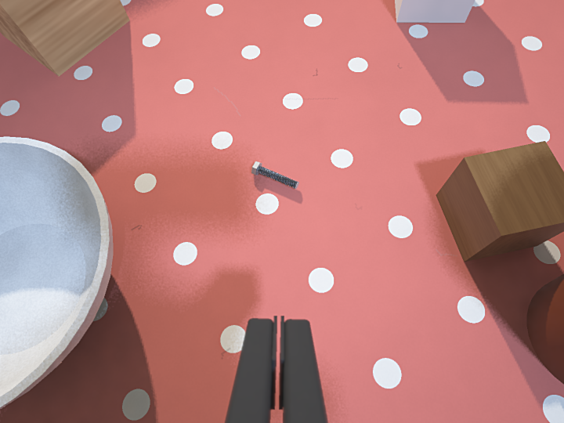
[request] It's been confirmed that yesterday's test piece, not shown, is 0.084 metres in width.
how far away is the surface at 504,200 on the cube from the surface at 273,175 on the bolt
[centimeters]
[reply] 9.8
